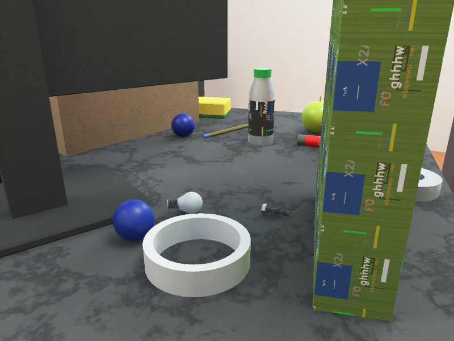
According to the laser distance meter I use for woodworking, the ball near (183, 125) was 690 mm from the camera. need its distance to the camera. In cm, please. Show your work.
Distance from the camera = 69.0 cm, as given
There's nothing to calculate: the depth is 69.0 cm.
